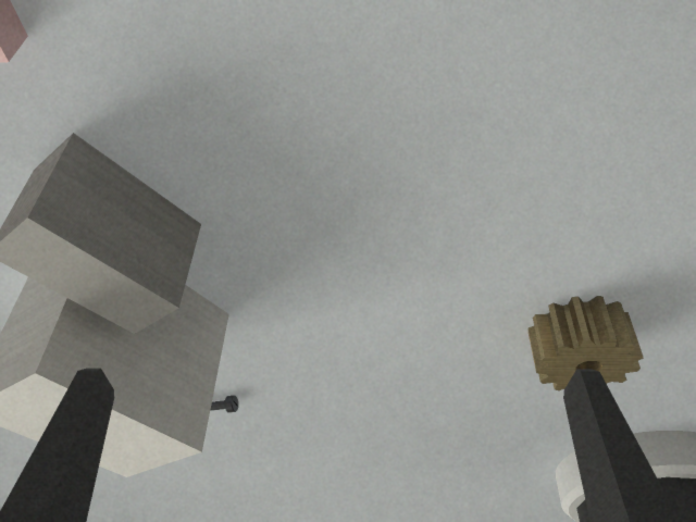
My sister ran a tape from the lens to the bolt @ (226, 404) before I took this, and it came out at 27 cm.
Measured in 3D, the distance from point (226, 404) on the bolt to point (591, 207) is 17 cm.
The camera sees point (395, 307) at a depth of 22 cm.
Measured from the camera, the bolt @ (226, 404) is 27 cm away.
